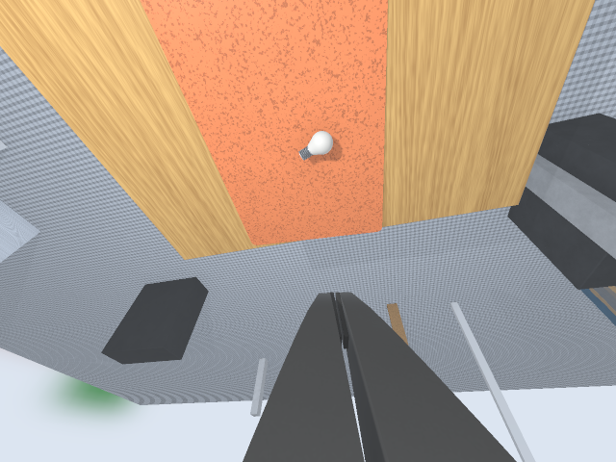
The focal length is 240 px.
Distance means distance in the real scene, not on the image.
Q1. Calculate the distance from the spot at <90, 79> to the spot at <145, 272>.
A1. about 80.6 in

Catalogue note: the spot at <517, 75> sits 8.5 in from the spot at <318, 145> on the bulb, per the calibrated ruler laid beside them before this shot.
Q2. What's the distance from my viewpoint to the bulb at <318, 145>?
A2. about 10.9 in

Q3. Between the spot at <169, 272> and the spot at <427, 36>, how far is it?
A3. about 80.8 in

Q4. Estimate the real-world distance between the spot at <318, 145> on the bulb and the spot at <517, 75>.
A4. 8.5 in

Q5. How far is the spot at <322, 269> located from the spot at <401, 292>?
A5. about 26.8 in

